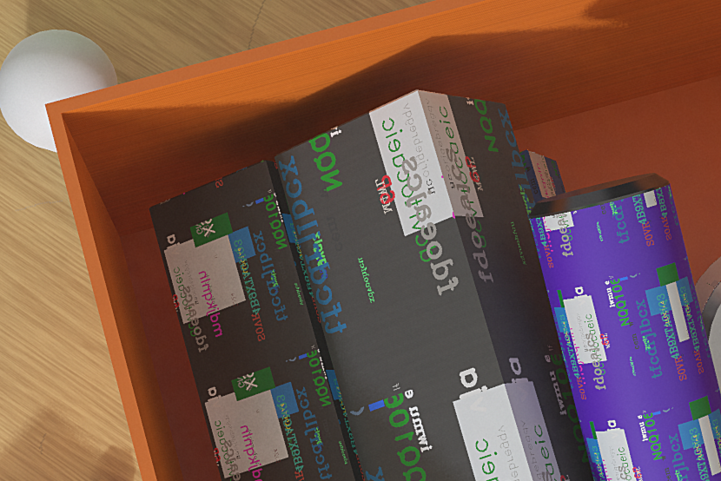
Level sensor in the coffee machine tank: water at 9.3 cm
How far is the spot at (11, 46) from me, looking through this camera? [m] Depth: 0.959 metres.
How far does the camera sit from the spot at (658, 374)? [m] It's about 0.715 metres away.
